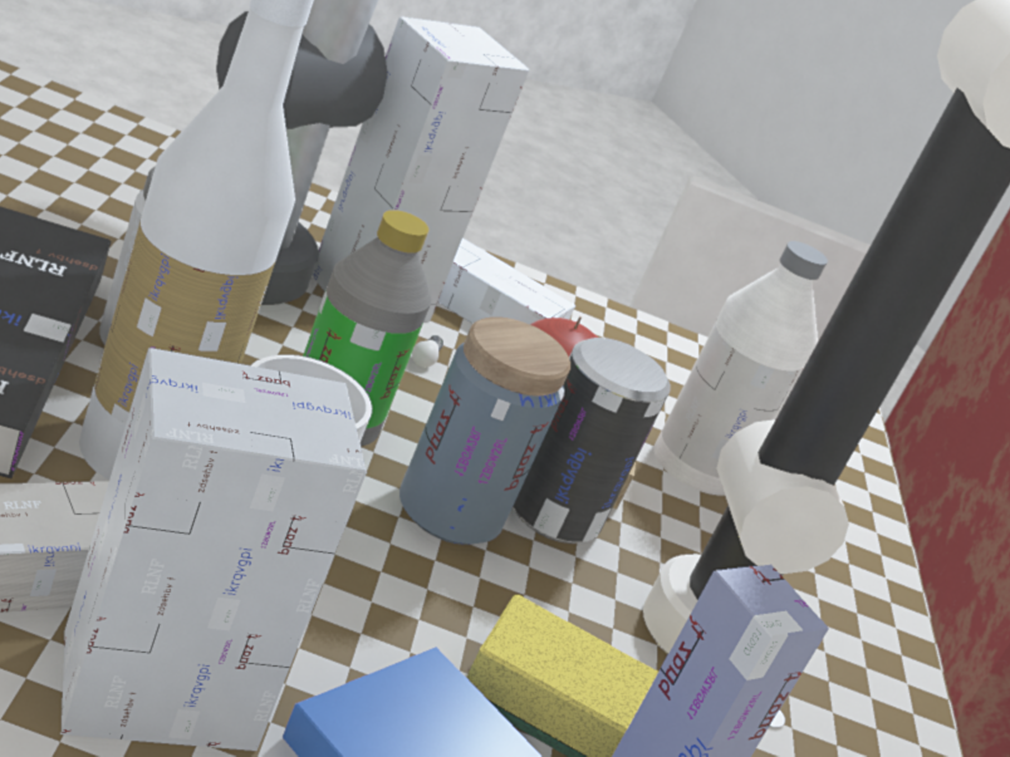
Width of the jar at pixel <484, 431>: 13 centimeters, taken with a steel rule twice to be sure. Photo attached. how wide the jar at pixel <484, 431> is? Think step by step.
Physical span ≈ 13.0 cm (given)
There's nothing to calculate: the width is 13.0 cm.
